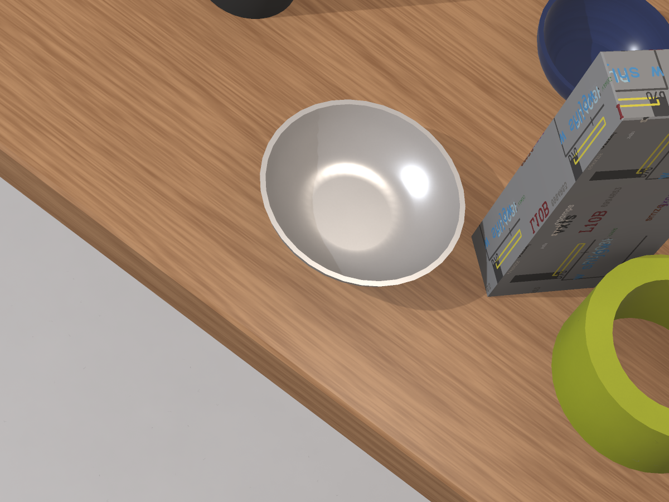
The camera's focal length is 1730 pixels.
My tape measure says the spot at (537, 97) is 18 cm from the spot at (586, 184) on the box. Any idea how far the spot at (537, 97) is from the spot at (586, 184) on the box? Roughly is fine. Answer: It comes to 18 cm.
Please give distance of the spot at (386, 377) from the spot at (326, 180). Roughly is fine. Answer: 11 cm
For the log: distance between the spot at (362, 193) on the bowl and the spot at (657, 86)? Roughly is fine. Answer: I get 20 cm.
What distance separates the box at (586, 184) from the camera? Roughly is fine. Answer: 81 cm.
